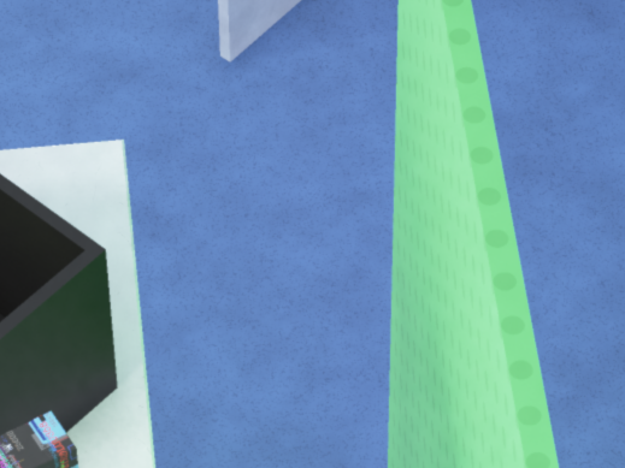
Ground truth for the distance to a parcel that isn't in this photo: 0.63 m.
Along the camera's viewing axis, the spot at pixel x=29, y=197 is 2.44 m out.
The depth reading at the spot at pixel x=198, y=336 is 3.33 m.
